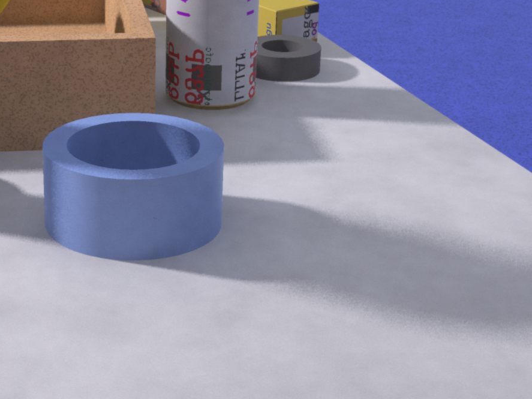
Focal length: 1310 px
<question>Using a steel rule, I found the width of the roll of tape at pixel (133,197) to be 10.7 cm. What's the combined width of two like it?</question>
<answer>That comes to 21.4 cm.</answer>
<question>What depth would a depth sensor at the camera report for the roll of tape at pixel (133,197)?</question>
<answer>Depth: 75.6 cm.</answer>
